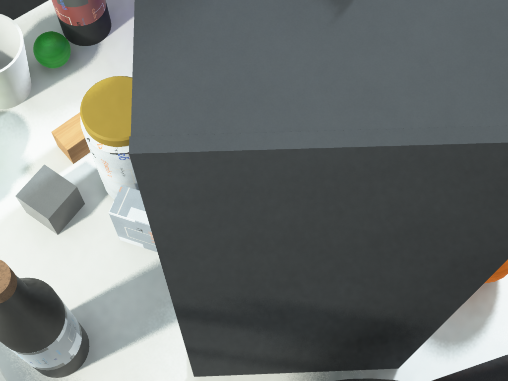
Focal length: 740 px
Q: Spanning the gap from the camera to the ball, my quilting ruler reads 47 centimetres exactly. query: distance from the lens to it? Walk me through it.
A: Distance = 47.0 cm (as stated)
There's nothing to calculate: the depth is 47.0 cm.
